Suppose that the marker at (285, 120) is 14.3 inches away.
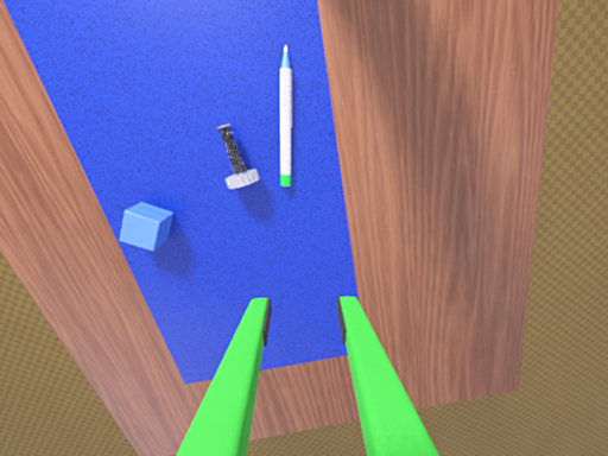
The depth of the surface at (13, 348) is 58 inches.
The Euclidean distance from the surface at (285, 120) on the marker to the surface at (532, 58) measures 13.5 inches.
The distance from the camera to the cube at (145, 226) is 14.7 inches.
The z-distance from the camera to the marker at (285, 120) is 14.3 inches.
